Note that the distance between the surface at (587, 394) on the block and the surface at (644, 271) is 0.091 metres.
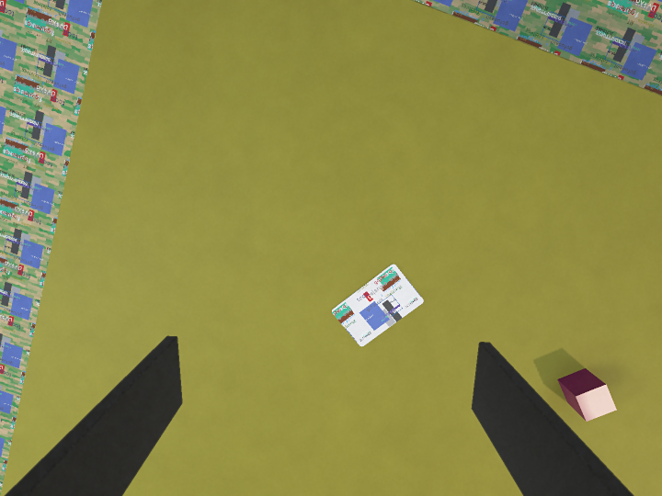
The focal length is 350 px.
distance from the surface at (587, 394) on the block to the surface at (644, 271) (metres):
0.091
